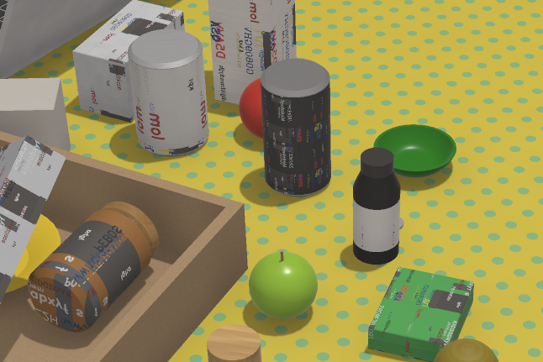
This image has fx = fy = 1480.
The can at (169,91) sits 1.46 m from the camera.
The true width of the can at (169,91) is 0.07 m.
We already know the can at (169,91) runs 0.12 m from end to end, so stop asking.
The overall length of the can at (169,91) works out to 0.12 m.
